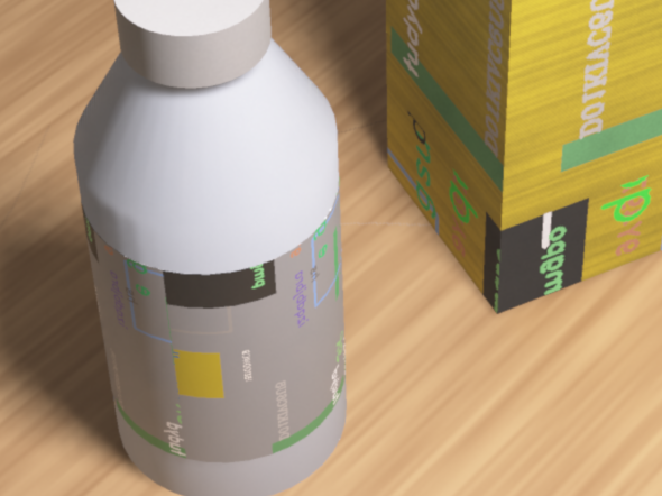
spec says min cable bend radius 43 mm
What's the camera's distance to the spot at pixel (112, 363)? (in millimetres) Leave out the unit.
457

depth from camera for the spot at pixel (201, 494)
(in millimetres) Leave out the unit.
469

